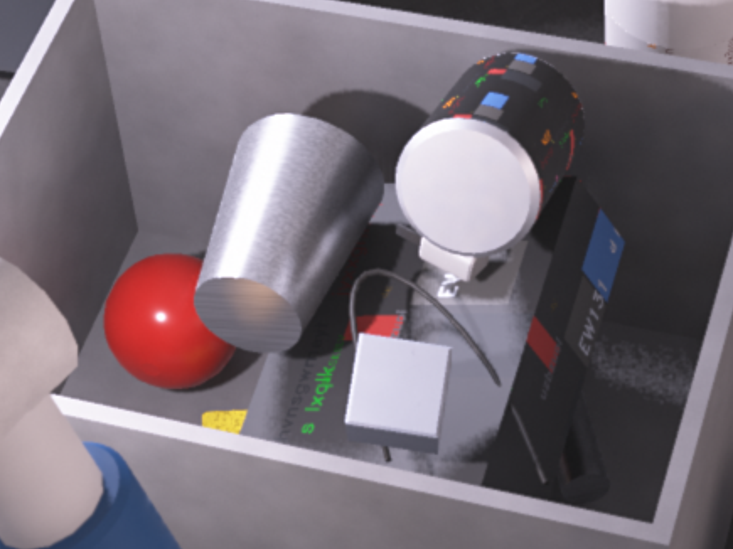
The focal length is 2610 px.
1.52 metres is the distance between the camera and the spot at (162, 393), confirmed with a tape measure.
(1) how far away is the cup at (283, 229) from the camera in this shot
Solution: 1.35 metres.
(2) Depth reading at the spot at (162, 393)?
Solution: 1.52 metres.
